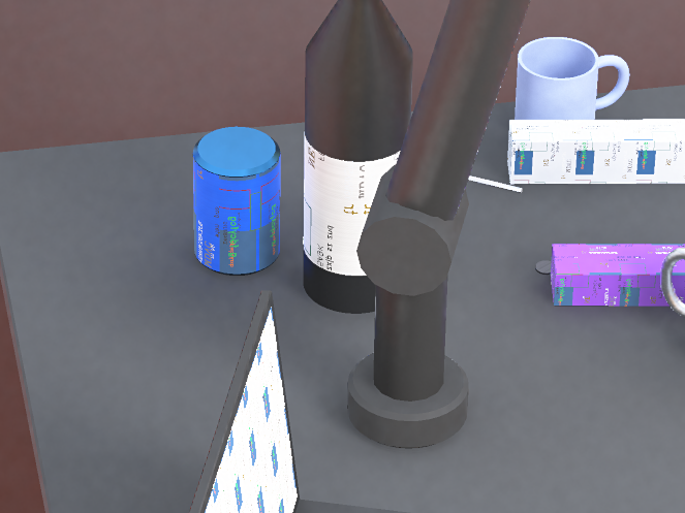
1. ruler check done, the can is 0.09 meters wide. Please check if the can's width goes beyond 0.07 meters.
yes
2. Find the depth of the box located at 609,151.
approx. 3.58 meters
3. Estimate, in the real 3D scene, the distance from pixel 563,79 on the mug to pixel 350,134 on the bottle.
approx. 0.41 meters
